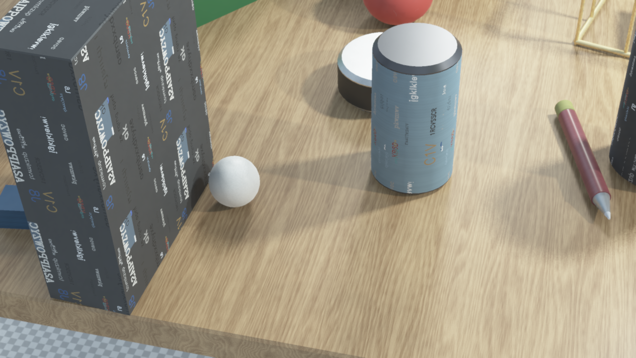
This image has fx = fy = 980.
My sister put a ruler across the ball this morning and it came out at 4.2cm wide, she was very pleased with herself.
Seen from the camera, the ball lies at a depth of 80.7cm.
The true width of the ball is 4.2cm.
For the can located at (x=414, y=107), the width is 7cm.
